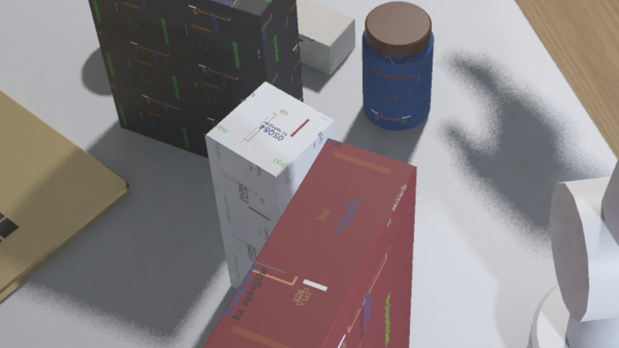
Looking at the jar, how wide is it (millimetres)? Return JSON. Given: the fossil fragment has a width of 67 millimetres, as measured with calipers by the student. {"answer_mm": 63}
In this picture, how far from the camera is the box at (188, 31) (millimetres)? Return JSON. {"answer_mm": 961}
